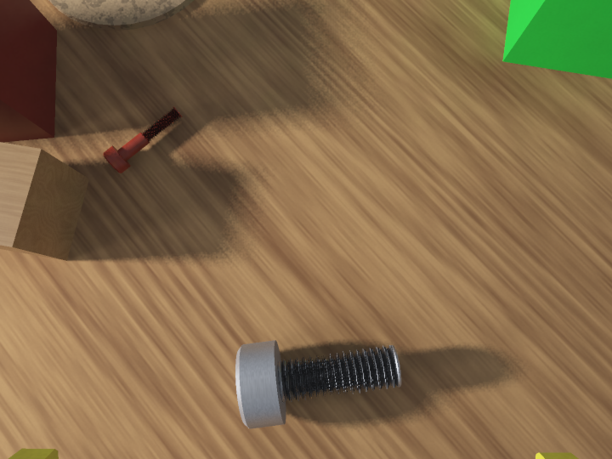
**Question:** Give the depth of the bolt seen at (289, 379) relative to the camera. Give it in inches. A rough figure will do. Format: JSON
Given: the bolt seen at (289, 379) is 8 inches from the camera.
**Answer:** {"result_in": 8}

